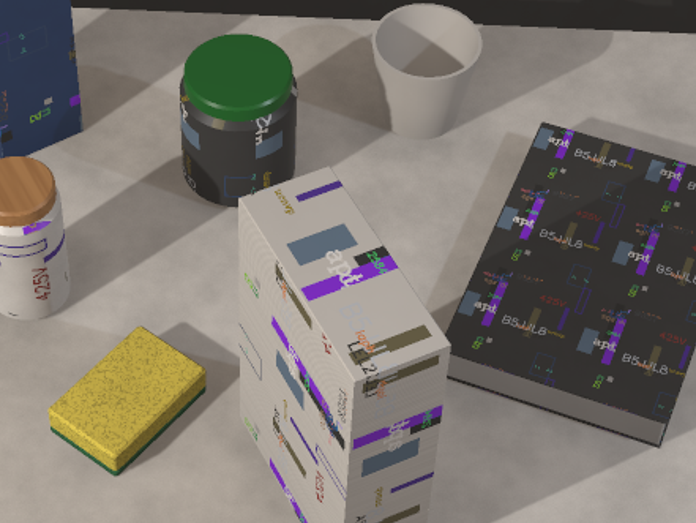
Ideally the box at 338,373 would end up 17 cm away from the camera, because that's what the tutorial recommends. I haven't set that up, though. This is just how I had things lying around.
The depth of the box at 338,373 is 113 cm.
